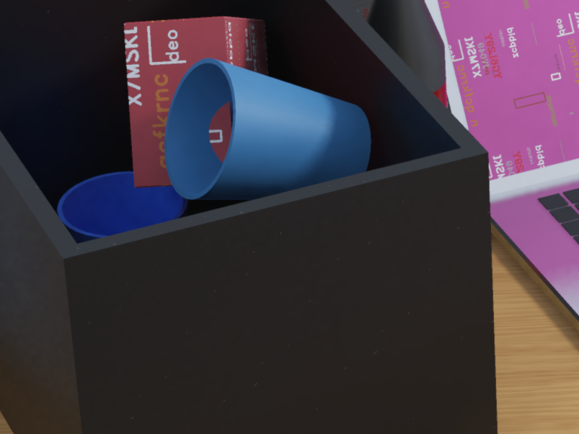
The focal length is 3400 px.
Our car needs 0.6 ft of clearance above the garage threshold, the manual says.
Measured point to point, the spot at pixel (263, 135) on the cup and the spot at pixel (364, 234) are 0.4 ft apart.
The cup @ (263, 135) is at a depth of 6.7 ft.
